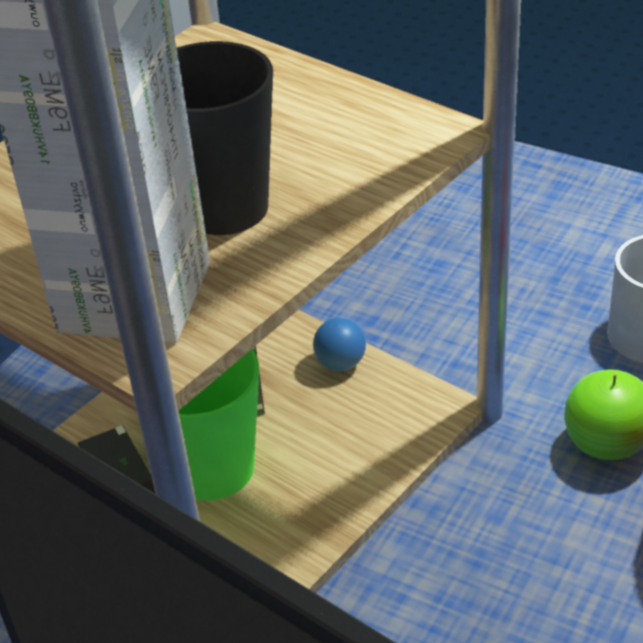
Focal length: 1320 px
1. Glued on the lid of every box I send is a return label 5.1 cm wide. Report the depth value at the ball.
103.2 cm.
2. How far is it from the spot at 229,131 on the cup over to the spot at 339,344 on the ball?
33 cm.
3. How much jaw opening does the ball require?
4.1 cm.
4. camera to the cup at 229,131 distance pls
72.5 cm.
